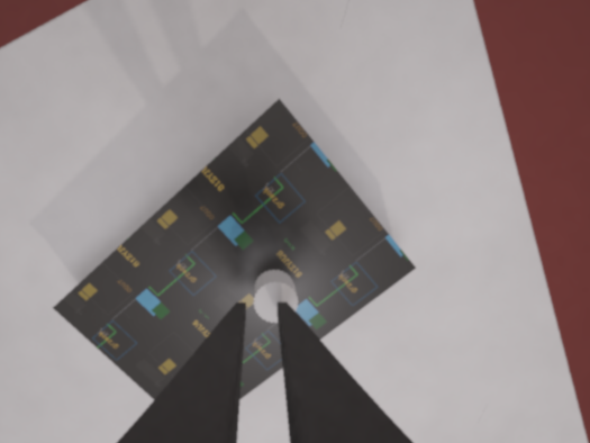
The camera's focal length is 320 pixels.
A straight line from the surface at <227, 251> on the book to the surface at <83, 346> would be 13.3 centimeters long.
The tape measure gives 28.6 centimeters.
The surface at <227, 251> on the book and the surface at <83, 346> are 28.6 centimeters apart.
